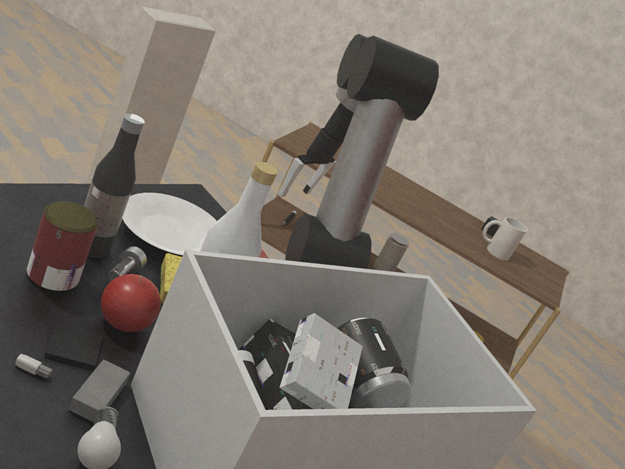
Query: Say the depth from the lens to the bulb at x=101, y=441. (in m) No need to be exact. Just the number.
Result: 0.85
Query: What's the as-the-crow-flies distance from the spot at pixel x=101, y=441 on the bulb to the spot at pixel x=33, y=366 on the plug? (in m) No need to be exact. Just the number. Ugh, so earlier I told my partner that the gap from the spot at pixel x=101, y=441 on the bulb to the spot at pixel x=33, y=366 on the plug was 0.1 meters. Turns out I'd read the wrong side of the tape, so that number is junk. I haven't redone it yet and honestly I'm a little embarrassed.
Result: 0.16
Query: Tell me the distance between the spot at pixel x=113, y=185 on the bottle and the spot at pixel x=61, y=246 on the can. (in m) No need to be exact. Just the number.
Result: 0.13
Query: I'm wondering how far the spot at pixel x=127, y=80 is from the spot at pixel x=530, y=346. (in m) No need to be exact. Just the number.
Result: 1.45
